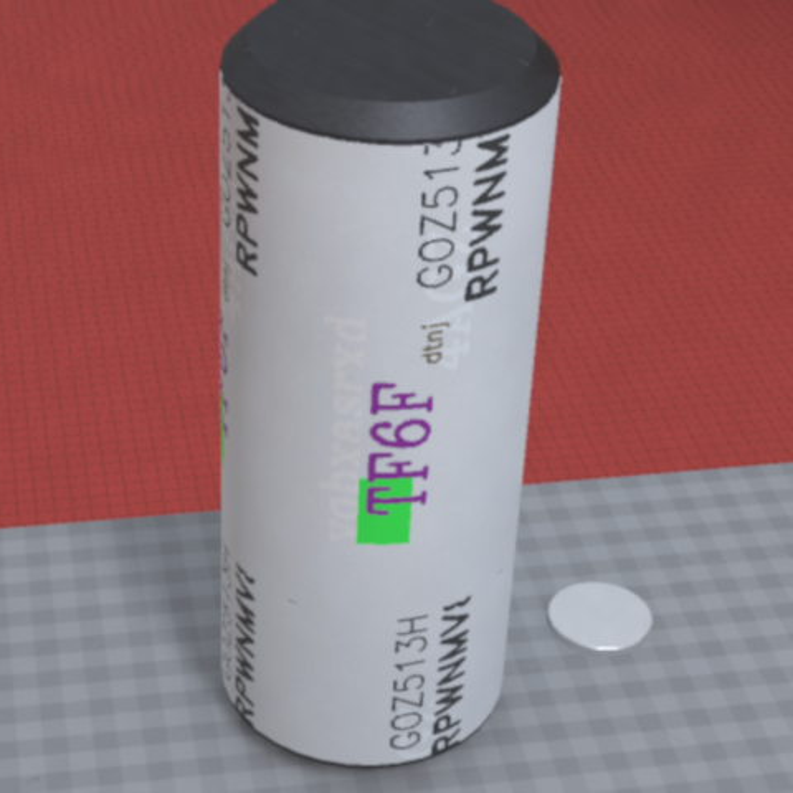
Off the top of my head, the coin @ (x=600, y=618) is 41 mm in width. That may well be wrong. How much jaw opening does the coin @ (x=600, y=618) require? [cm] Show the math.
Distance from the camera ≈ 41.3 cm
Endpoints: (547, 619), (651, 619)
Apparent size = 651 - 547 = 104 px
Focal length ≈ 2090 px
Actual size = distance from the camera × apparent size / focal length = 41.3 × 104 / 2090 = 2.1 cm
